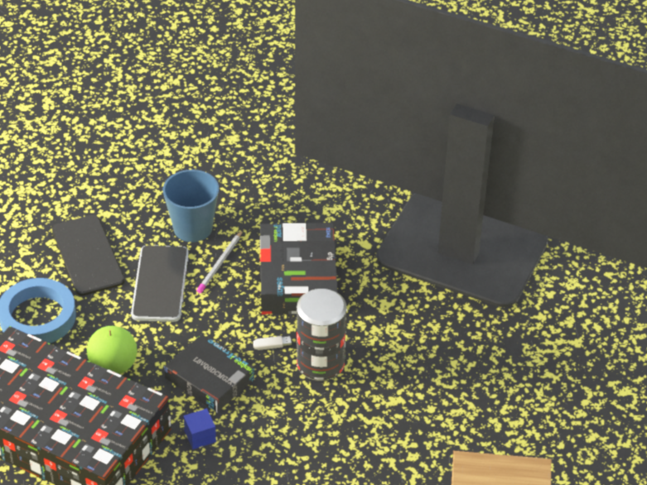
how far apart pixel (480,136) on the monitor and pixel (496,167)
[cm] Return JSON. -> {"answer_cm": 8}
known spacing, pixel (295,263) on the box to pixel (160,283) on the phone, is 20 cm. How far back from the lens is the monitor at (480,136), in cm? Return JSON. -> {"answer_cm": 242}
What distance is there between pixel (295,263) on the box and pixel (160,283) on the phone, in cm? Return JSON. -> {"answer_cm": 20}
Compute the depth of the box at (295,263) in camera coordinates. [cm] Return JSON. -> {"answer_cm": 254}
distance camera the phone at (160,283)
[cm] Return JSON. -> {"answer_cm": 256}
